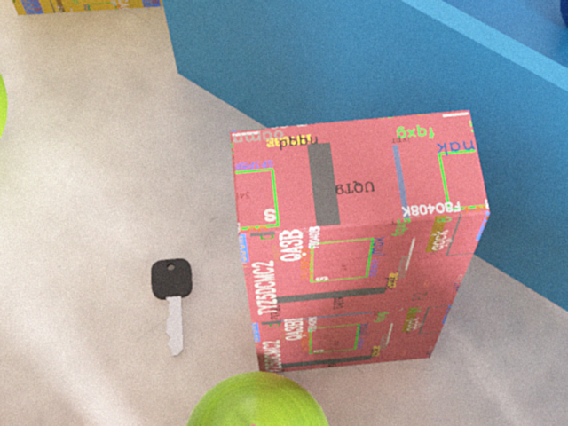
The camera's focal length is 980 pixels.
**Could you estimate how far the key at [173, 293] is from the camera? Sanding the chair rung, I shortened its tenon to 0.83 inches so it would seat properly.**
~19.9 inches

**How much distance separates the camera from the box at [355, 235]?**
~13.3 inches

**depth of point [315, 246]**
~13.6 inches

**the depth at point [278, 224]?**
~13.1 inches

